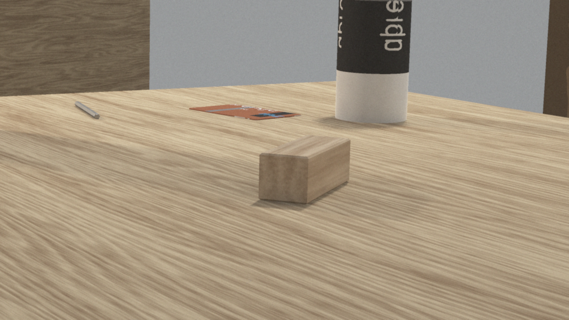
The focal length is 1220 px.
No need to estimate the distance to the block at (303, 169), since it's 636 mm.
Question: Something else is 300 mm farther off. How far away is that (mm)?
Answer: It works out to 936 mm.

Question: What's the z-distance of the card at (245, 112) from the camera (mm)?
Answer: The depth is 999 mm.

